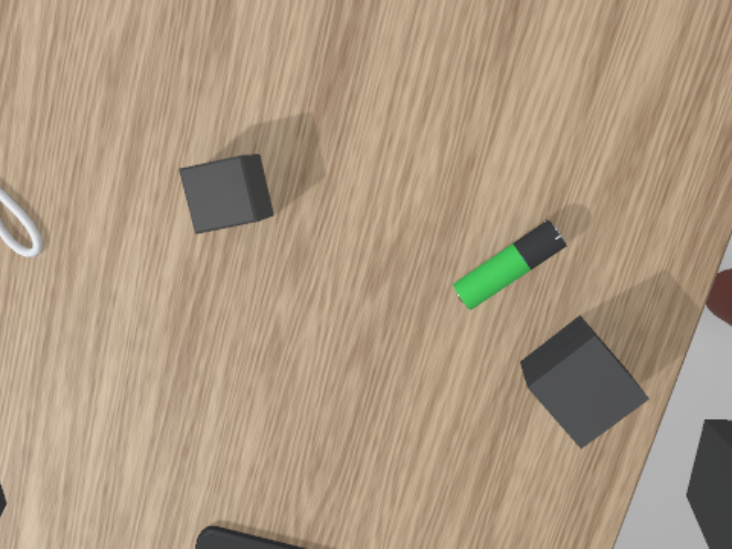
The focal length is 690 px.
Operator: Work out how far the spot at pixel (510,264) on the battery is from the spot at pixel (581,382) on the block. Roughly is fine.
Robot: 0.07 metres.
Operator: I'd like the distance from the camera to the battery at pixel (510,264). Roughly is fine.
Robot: 0.38 metres.
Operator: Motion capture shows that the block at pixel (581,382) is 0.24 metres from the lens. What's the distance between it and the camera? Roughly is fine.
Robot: 0.24 metres.
